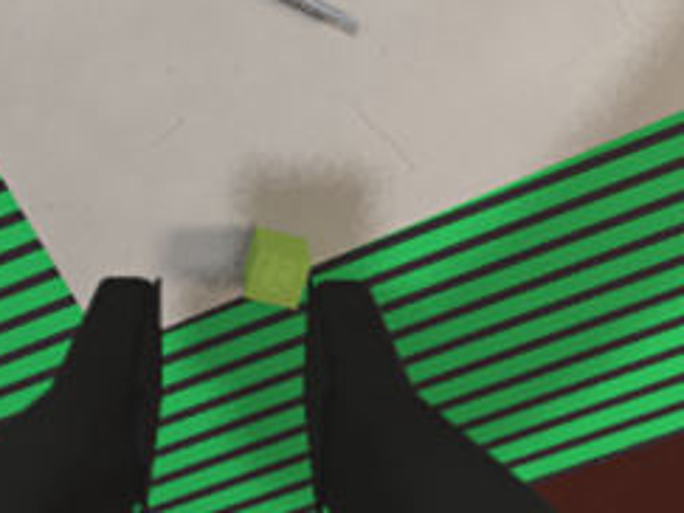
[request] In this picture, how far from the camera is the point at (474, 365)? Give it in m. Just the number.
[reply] 0.509
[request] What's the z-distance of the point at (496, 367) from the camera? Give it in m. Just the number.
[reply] 0.512
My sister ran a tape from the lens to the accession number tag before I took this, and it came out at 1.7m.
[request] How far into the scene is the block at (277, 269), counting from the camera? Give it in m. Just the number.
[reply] 0.433
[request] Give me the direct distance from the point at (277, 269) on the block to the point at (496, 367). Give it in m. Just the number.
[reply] 0.154
